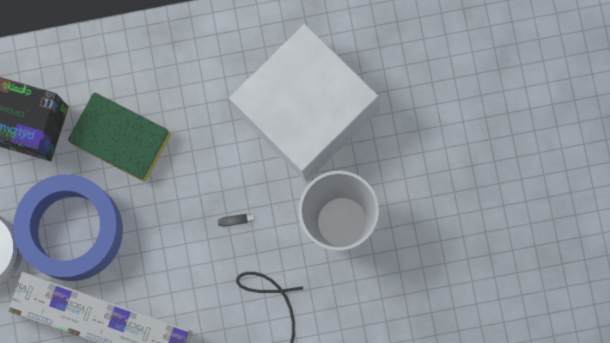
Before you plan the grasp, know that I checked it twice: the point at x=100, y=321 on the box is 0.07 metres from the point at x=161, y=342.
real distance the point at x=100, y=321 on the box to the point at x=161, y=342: 0.07 metres.
